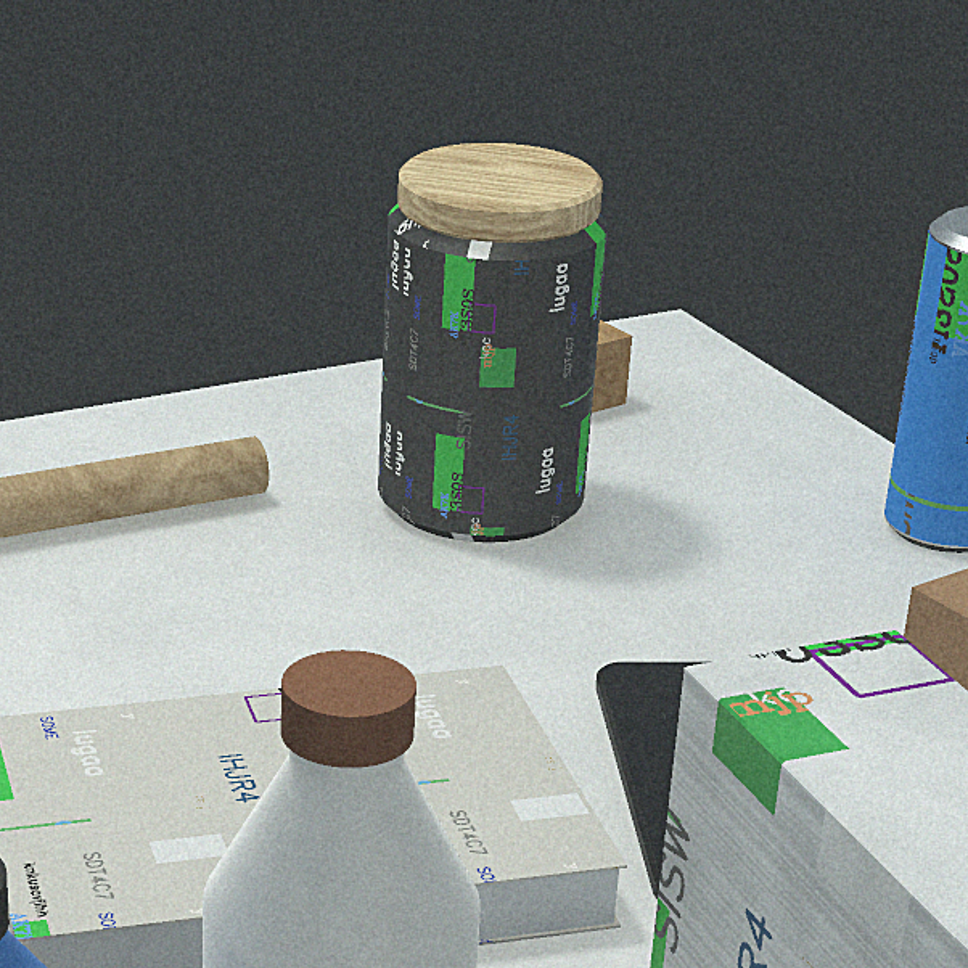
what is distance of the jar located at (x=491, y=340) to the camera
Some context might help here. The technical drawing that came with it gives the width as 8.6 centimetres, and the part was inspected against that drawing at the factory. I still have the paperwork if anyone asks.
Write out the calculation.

Physical span: about 8.6 cm (as stated)
Edge pixels: (384, 338), (597, 346)
Span in the image = sqrt((597 - 384)^2 + (346 - 338)^2) = 213 px
Focal length: about 2520 px
Distance from the camera = focal length * physical span / span in the image = 2520 * 8.6 / 213 = 101.7 cm
